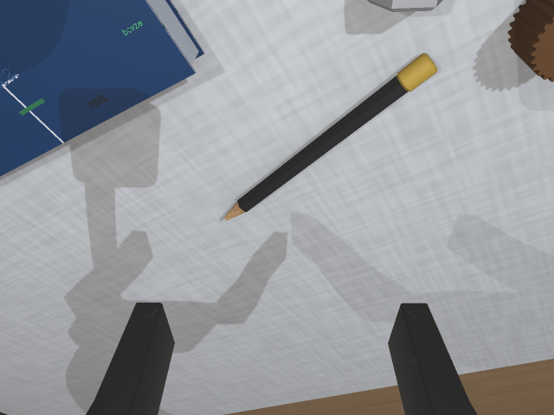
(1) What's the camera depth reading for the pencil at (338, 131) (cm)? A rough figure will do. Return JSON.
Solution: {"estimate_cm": 18}
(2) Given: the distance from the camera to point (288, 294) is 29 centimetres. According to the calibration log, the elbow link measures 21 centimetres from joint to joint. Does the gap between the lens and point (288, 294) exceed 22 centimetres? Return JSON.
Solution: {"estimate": true}
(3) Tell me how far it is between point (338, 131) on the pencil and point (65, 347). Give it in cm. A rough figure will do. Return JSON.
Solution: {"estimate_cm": 35}
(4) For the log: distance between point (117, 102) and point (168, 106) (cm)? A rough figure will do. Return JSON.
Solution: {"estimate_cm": 3}
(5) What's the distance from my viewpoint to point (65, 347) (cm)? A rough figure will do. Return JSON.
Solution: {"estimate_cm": 37}
